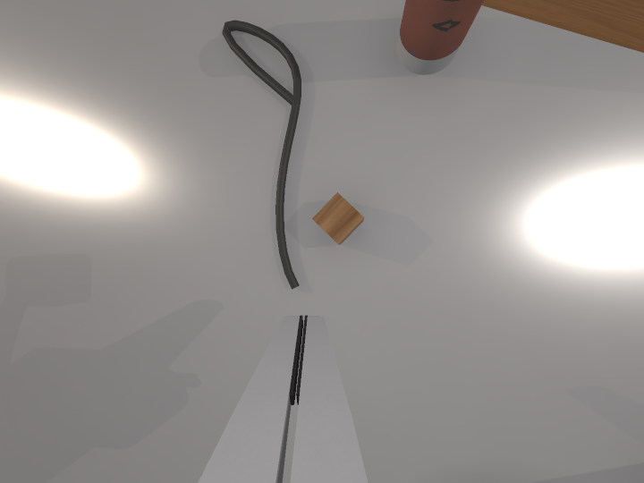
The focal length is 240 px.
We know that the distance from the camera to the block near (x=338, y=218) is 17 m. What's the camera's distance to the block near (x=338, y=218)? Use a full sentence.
About 17 centimetres, going by the photo. Is 17 m a typo?
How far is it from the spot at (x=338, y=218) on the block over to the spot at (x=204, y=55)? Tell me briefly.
Straight line: 19.7 centimetres.
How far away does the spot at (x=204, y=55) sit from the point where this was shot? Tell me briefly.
Maybe 21.6 centimetres.
